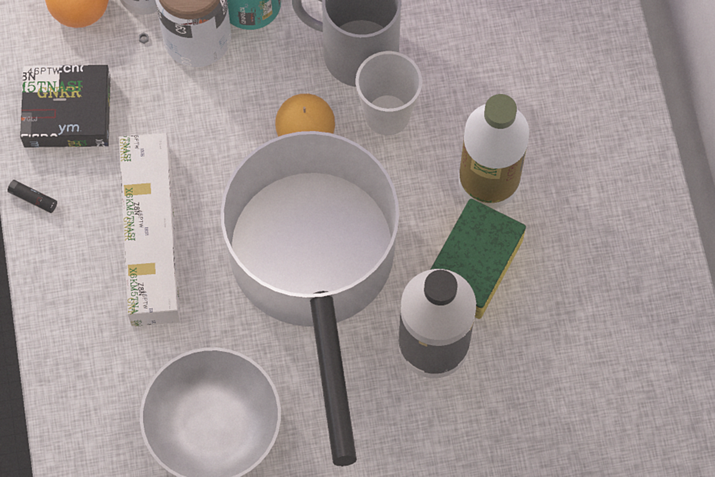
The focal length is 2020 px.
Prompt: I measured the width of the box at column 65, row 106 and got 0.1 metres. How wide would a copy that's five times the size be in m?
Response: 0.5

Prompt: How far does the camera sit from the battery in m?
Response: 2.3

